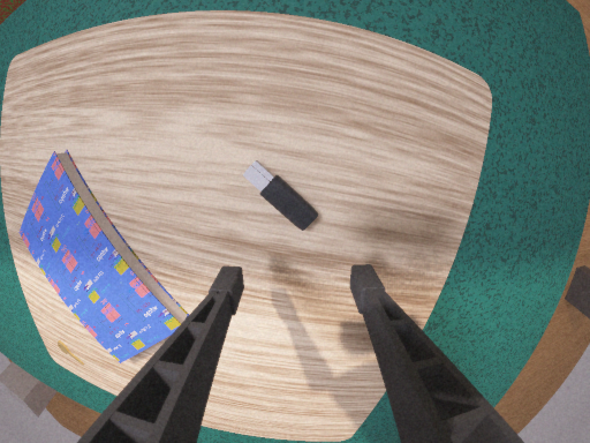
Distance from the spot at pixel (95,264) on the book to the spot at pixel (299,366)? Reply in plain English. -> Straight-line distance, the spot at pixel (95,264) on the book to the spot at pixel (299,366): 19.6 centimeters.
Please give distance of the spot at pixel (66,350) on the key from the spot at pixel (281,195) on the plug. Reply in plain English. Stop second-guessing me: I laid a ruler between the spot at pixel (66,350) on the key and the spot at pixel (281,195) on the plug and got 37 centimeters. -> The 3D distance between the spot at pixel (66,350) on the key and the spot at pixel (281,195) on the plug comes to 37 centimeters.
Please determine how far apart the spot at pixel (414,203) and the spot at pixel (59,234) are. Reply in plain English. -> The straight-line distance between the spot at pixel (414,203) and the spot at pixel (59,234) is 28.6 centimeters.
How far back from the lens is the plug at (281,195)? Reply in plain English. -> Along the camera's viewing axis, the plug at (281,195) is 14.9 centimeters out.
